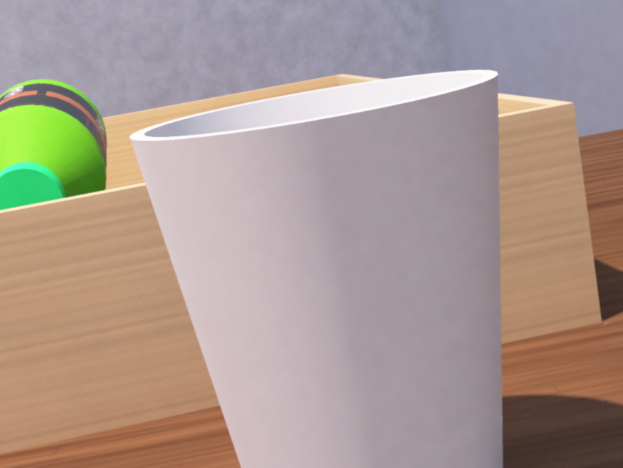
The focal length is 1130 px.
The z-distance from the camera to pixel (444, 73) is 27 cm.
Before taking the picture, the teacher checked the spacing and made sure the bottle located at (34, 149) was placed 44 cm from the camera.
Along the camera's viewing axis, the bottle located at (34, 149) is 44 cm out.
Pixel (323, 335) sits 21 cm from the camera.
